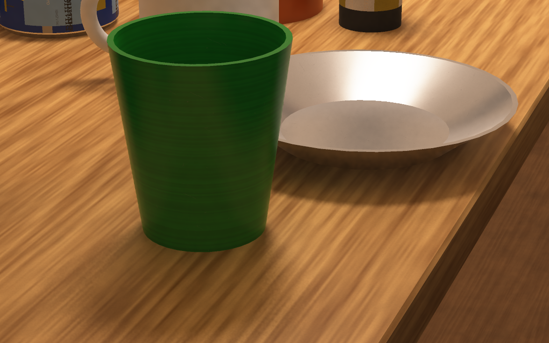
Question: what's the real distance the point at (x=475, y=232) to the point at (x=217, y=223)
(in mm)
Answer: 148 mm

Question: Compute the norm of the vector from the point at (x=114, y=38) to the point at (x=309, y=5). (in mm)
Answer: 372 mm

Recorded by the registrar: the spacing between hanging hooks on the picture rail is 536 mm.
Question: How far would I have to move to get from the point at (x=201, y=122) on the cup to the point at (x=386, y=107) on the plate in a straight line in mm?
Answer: 224 mm

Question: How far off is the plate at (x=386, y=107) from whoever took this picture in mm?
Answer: 823 mm

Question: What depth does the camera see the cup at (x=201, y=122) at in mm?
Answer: 622 mm

